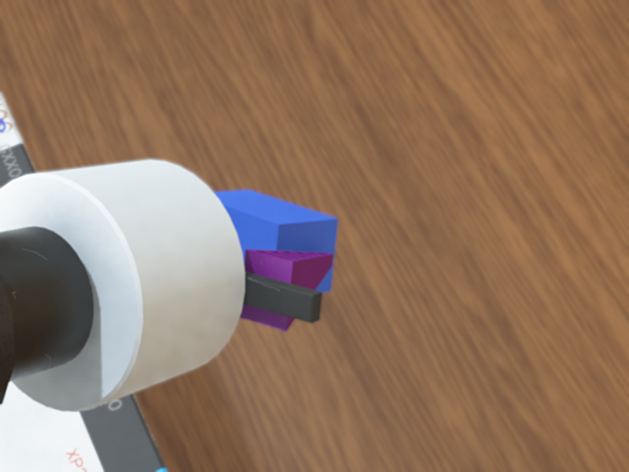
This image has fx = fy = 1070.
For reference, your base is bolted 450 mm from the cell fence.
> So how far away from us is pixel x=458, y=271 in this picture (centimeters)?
131.6
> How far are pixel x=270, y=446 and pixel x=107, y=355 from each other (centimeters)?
91.6
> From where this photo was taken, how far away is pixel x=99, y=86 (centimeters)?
142
